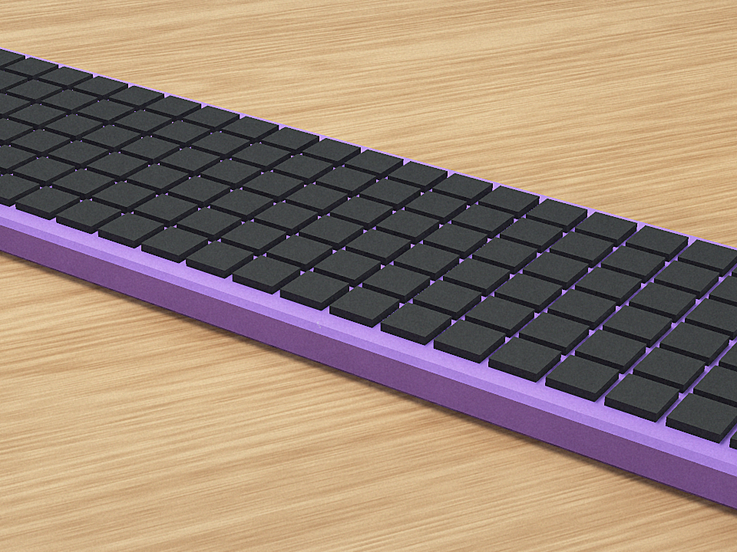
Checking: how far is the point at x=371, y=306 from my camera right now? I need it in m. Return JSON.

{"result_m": 0.535}

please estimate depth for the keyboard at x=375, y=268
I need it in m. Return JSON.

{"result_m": 0.561}

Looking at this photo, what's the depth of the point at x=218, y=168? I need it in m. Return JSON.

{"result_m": 0.627}

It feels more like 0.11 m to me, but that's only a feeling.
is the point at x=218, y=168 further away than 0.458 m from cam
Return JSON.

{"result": true}

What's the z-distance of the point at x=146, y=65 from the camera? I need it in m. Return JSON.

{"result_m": 0.767}

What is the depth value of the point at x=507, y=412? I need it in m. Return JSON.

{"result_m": 0.5}

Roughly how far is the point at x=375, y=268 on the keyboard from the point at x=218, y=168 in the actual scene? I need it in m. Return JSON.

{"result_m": 0.095}

